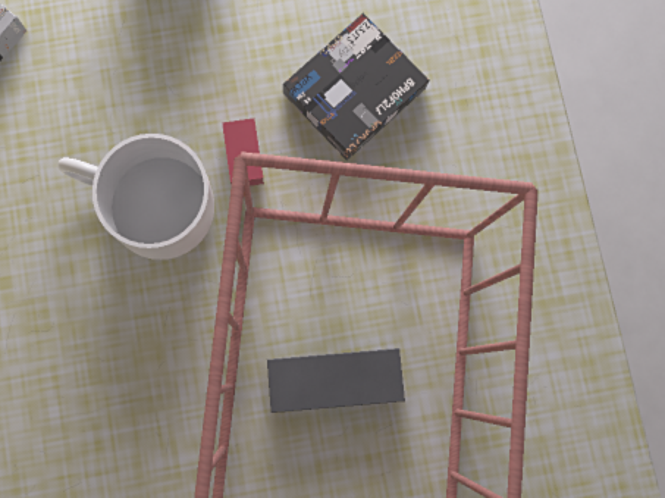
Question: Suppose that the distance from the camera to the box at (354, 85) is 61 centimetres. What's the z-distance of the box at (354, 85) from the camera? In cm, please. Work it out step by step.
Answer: Depth = 61.0 cm (given)
There's nothing to calculate: the depth is 61.0 cm.
